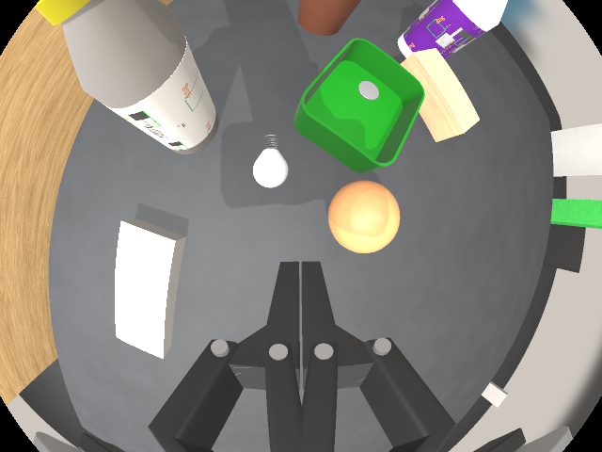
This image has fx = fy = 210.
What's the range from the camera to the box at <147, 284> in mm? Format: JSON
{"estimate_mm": 137}
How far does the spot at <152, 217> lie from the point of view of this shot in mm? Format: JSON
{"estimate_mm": 160}
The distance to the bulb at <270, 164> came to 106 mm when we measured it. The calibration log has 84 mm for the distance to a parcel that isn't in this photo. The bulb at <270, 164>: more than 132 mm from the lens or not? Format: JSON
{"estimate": false}
